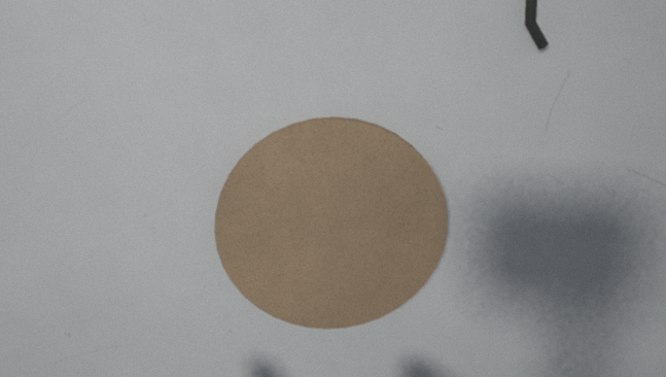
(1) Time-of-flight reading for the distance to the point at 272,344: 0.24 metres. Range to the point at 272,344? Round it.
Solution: 0.24 metres
